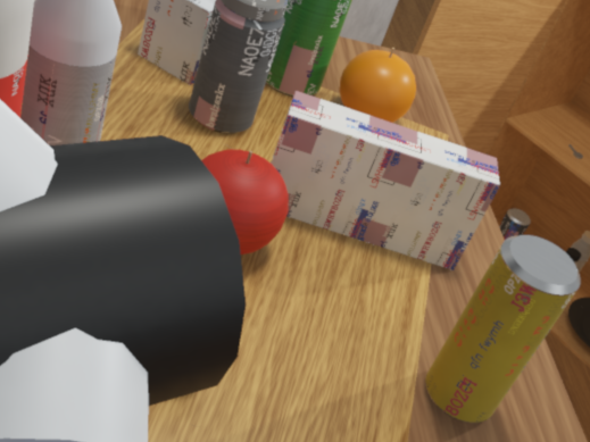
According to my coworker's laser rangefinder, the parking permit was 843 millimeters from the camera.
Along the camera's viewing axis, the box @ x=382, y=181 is 673 millimeters out.
